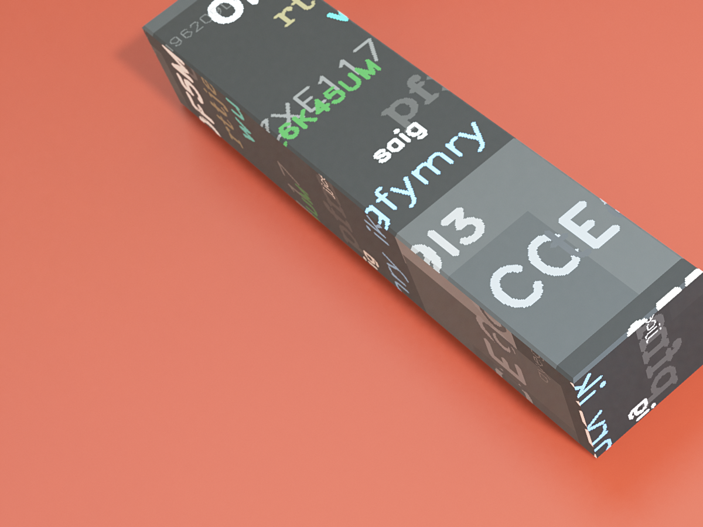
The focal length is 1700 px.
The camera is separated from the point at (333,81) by 19 in.
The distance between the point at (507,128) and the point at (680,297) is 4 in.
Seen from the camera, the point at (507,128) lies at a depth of 18 in.
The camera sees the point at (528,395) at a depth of 16 in.
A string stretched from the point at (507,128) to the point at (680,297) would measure 4 in.
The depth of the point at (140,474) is 17 in.
